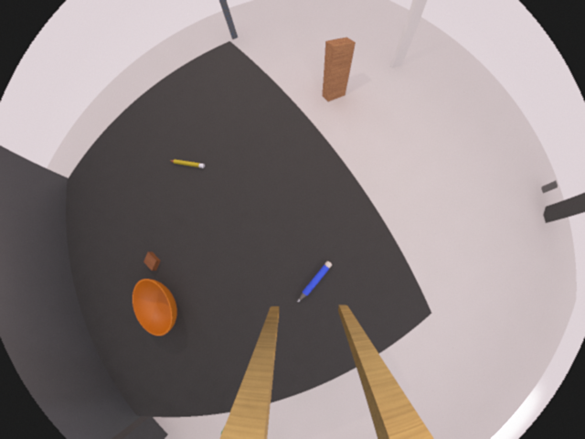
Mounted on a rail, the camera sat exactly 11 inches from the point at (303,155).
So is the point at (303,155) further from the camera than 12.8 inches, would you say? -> nope
